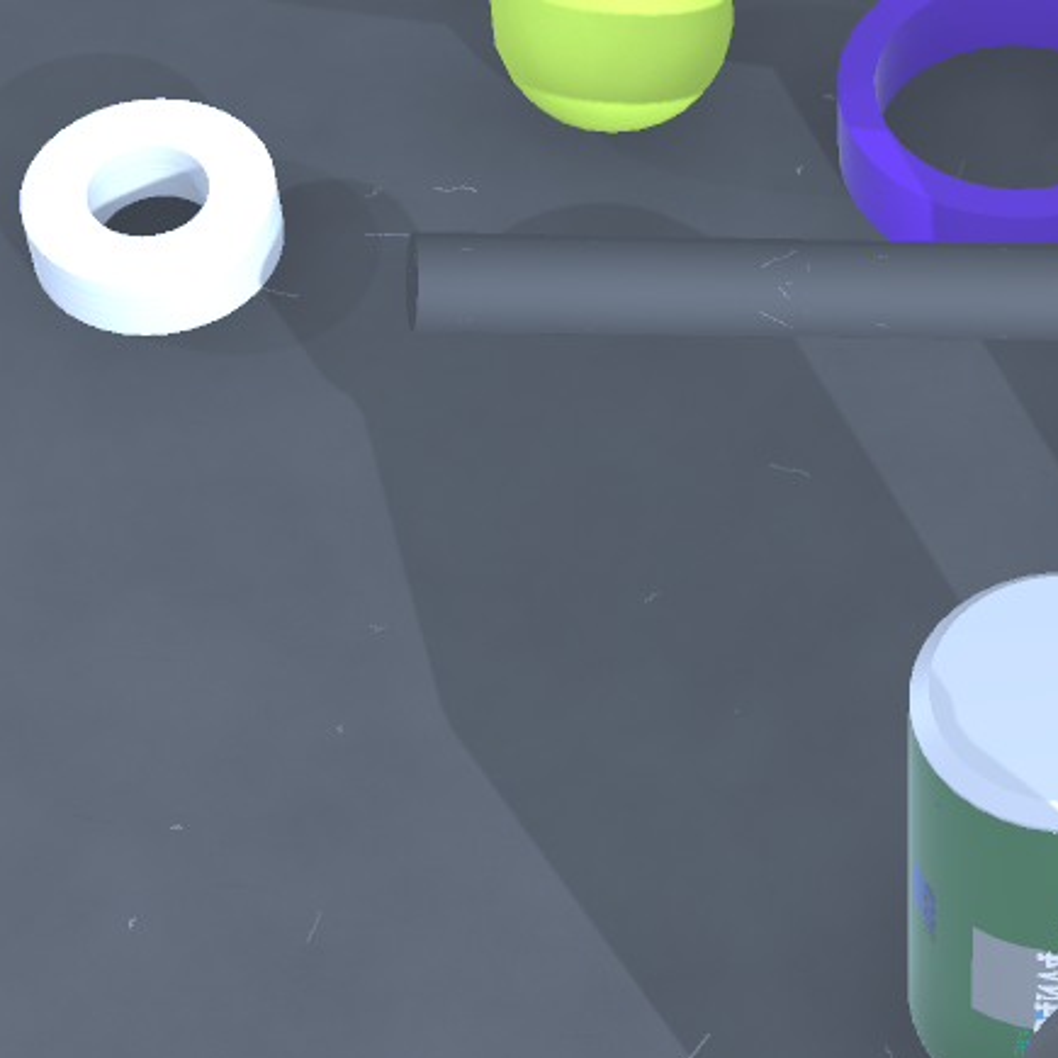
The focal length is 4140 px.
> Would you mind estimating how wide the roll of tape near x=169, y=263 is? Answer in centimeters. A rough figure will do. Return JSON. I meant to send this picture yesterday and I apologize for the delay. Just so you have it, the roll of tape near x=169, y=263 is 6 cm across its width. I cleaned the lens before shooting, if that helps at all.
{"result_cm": 6}
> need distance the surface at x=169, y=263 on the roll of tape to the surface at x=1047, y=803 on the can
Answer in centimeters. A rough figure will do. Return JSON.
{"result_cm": 32}
